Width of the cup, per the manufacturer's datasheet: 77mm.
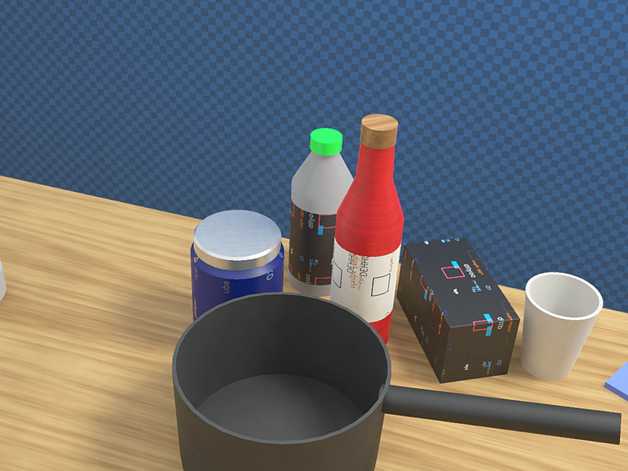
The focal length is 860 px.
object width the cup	77mm
